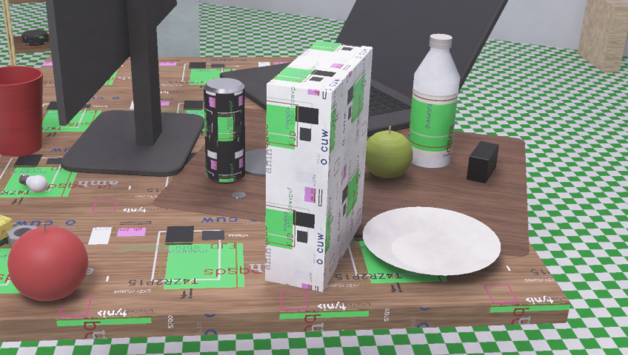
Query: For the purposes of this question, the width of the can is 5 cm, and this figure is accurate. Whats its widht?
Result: 5 cm
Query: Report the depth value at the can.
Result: approximately 99.3 cm
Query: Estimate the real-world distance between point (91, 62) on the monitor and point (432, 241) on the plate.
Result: approximately 43.5 cm
